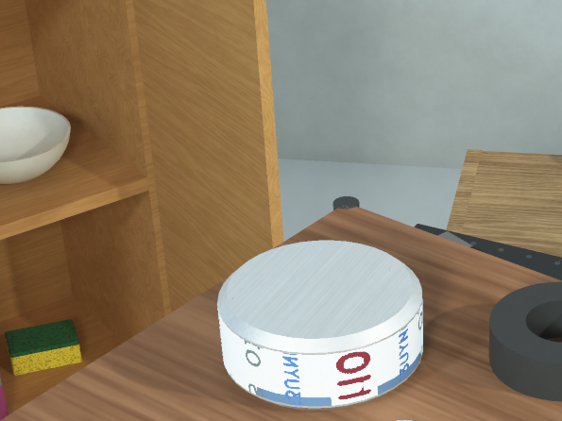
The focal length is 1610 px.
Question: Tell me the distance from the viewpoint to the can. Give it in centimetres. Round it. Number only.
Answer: 64

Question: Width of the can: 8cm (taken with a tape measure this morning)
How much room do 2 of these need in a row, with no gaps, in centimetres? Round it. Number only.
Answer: 16

